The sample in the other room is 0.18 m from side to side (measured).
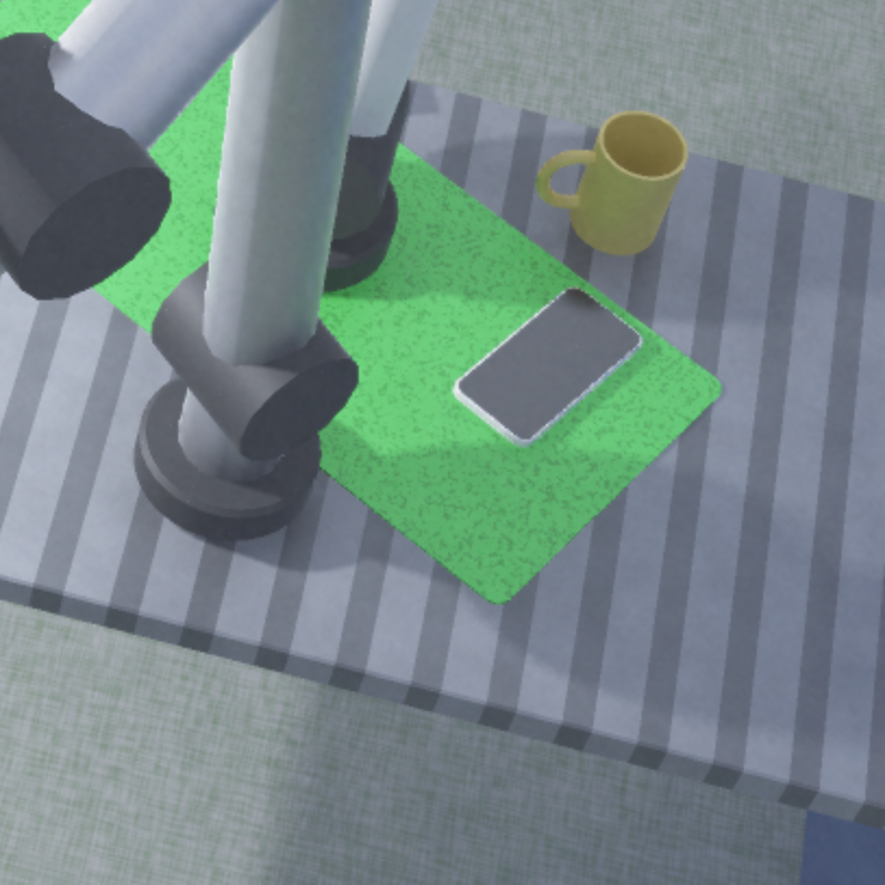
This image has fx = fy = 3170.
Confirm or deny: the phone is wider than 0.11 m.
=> No
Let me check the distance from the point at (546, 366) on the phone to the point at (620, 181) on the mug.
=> Approx. 0.15 m
